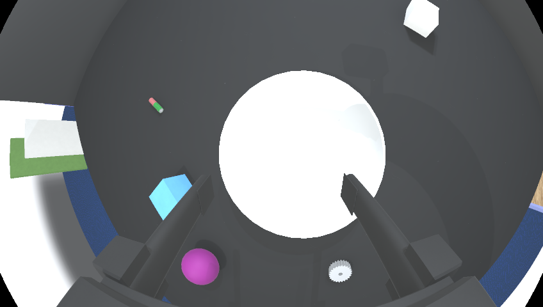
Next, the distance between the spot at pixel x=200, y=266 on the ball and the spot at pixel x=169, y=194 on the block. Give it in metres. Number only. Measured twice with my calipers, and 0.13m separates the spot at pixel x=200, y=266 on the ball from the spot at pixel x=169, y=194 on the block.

0.13

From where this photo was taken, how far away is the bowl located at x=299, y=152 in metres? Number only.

0.257

